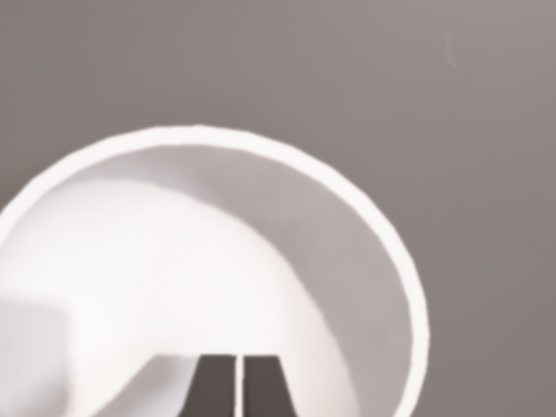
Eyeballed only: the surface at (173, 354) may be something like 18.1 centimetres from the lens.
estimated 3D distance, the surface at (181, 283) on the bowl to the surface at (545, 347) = 10.1 centimetres
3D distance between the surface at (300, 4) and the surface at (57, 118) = 6.3 centimetres
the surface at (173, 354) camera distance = 15.1 centimetres
